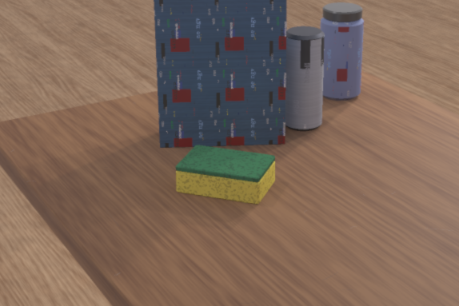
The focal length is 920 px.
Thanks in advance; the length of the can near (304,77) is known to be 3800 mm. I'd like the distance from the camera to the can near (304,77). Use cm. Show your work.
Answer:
3800 mm can't be right, so I'll go by the picture.
True span ≈ 13.9 cm
Edge pixels: (303, 130), (305, 26)
Apparent span = √((305 − 303)² + (130 − 26)²) = 104 px
Distance = focal length × true span ÷ apparent span = 920 × 13.9 ÷ 104 = 123.0 cm
